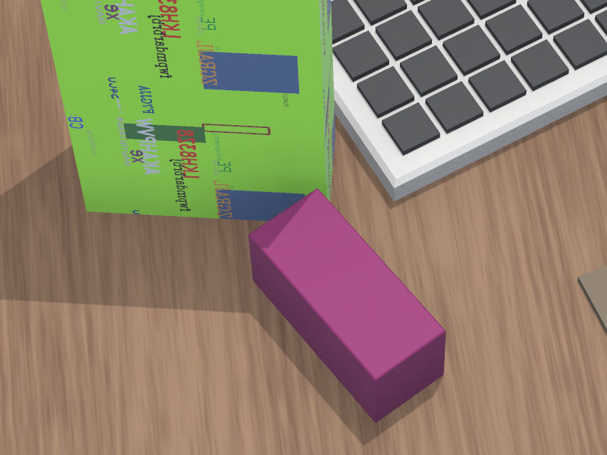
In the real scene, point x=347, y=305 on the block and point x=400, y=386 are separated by 1.4 inches, point to point.
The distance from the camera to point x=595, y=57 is 35.3 inches.
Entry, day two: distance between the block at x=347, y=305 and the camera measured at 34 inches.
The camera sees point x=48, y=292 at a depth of 35.9 inches.
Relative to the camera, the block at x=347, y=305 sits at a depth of 34 inches.
